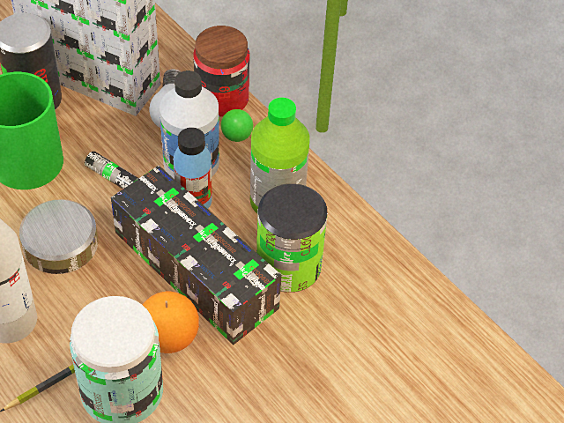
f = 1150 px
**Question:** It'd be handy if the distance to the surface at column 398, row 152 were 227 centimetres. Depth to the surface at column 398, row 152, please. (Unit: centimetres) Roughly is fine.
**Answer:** The depth is 255 centimetres.

